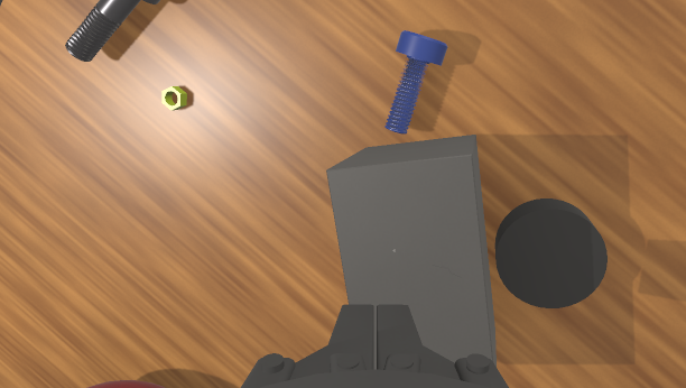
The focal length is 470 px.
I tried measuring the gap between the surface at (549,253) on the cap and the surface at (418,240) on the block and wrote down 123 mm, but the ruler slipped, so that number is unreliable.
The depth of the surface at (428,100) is 195 mm.
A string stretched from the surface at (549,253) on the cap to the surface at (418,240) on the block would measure 62 mm.
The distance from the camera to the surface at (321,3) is 199 mm.
